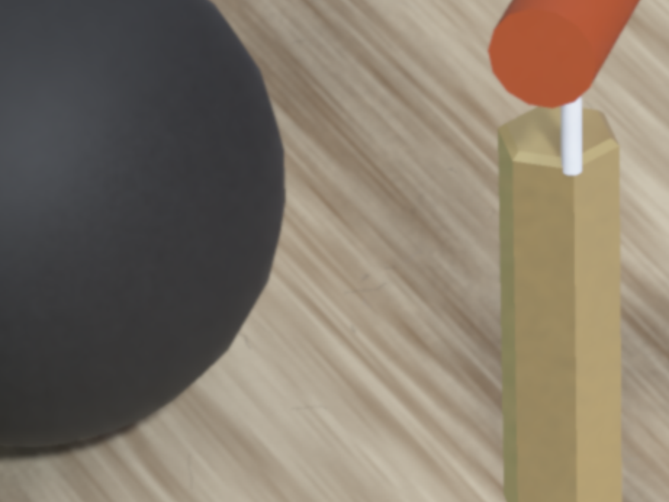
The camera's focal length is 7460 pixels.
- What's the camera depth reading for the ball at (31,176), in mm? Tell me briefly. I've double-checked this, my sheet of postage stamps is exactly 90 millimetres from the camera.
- It's roughly 916 millimetres from the lens.
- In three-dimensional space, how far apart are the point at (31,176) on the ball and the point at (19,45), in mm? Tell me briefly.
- About 17 millimetres, straight-line.
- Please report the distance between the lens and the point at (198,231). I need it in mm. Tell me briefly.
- Maybe 926 millimetres.
